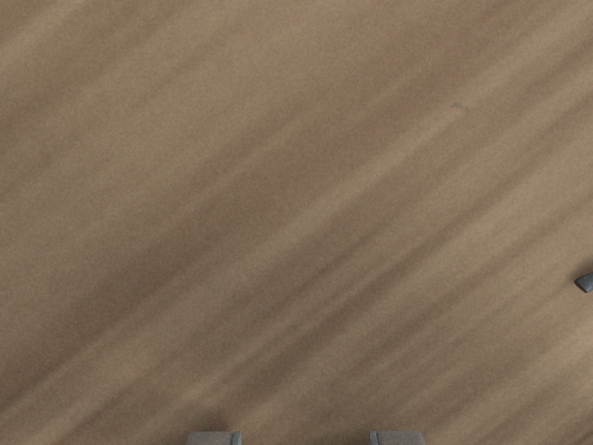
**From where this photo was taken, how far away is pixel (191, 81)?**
7.3 cm.

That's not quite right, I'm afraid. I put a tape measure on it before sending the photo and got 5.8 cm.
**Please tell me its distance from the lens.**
5.8 cm.

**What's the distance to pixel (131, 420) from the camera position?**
7 cm.

